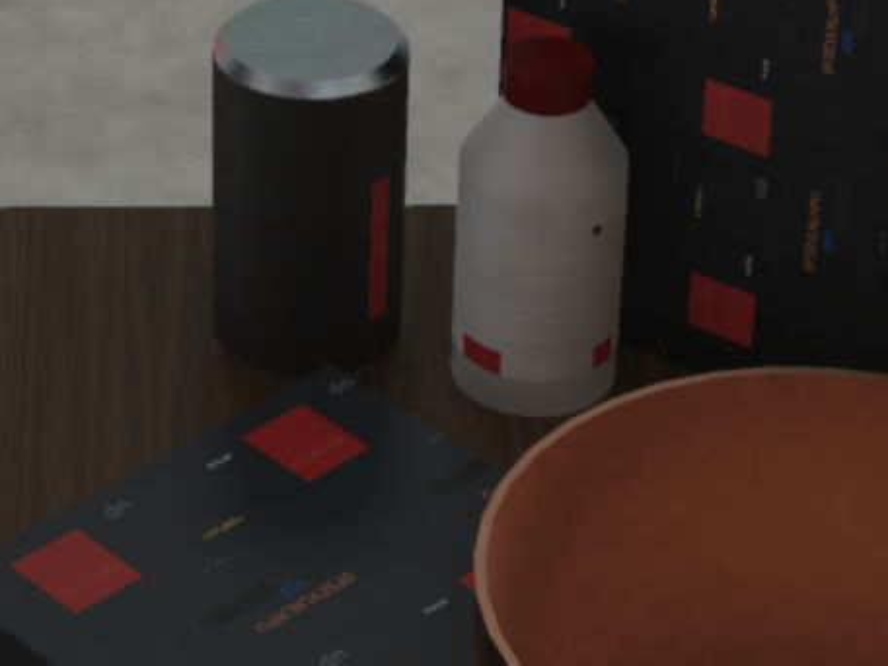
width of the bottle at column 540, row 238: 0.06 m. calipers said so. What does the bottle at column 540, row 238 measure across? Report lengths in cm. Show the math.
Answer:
Real size ≈ 6.0 cm (your figure)
So the width is 6.0 cm.
